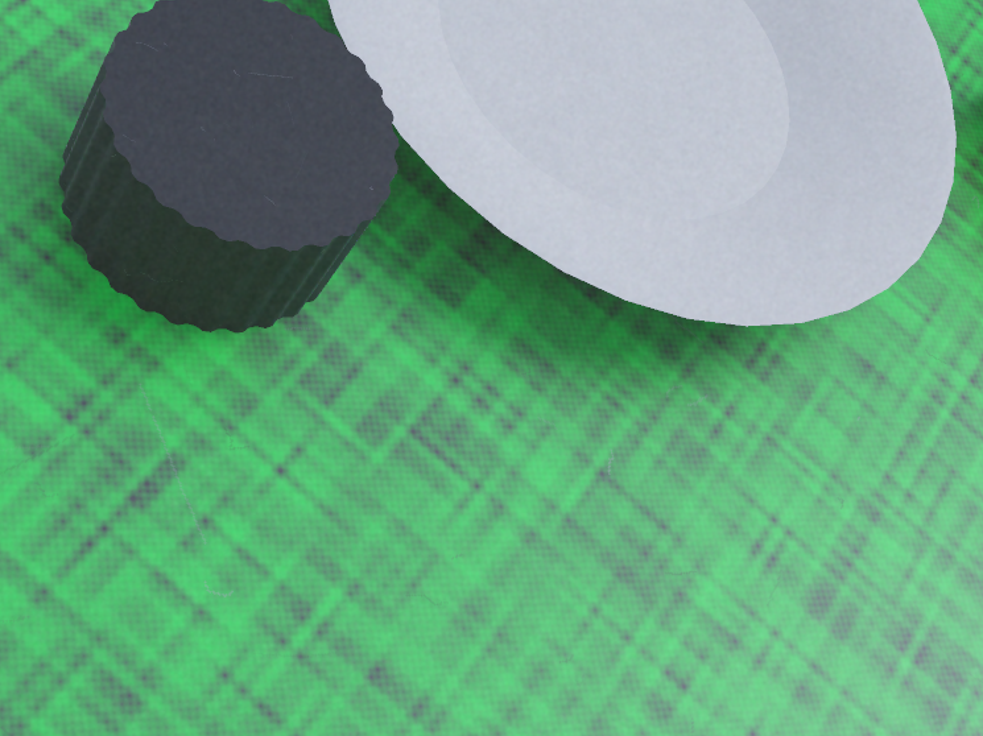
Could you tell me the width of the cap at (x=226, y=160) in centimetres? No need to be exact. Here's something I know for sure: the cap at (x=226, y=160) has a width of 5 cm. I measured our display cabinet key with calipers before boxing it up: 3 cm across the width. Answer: 5 cm
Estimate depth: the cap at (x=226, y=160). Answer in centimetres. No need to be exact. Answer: approx. 31 cm
